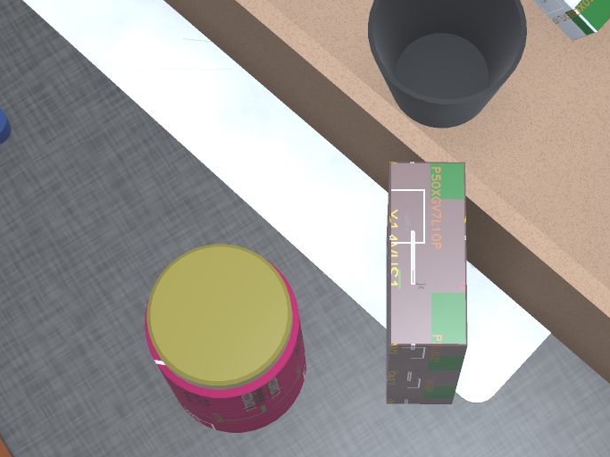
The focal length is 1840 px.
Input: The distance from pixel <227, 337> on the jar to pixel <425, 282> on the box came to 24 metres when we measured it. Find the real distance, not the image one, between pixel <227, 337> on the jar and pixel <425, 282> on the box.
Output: About 0.11 metres, going by the photo. Is 24 metres a typo?
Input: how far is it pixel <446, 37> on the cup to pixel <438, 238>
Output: about 0.24 metres
